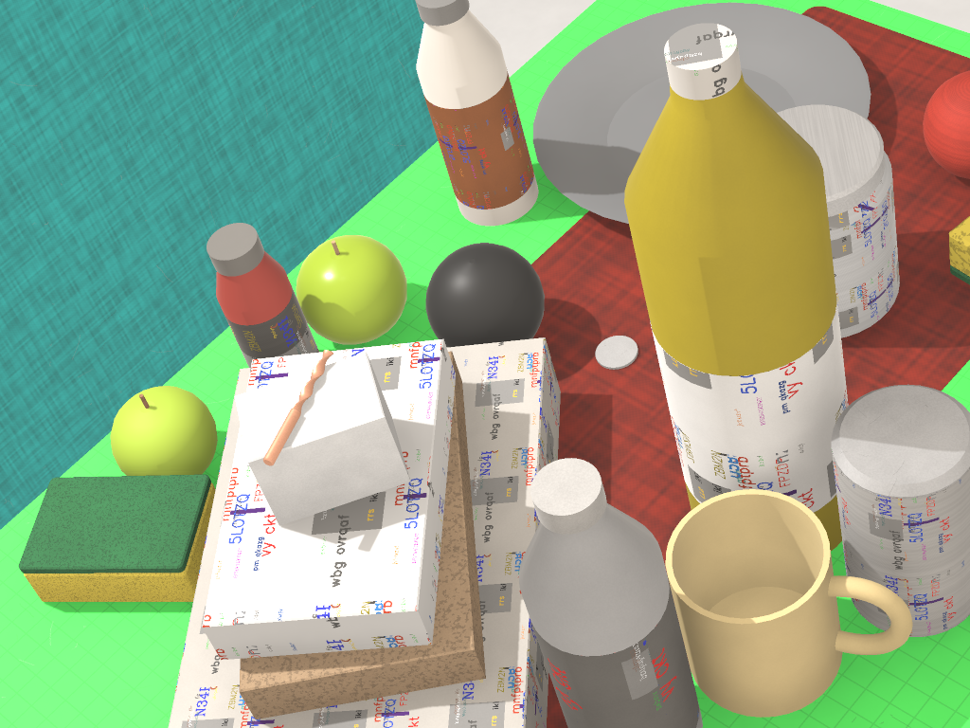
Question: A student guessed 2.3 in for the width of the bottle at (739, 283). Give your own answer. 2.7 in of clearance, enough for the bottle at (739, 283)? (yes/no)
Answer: No.

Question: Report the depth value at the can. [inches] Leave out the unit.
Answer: 31.9

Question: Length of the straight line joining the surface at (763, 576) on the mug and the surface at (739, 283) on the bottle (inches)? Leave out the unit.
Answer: 8

